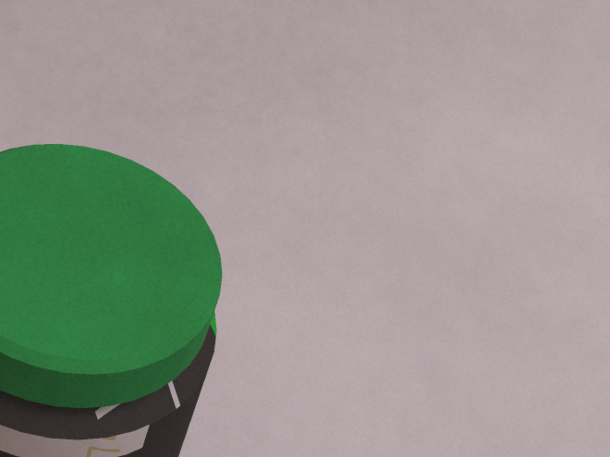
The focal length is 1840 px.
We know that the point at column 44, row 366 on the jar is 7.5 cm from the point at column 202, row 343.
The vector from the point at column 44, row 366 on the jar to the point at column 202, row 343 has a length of 7.5 cm.
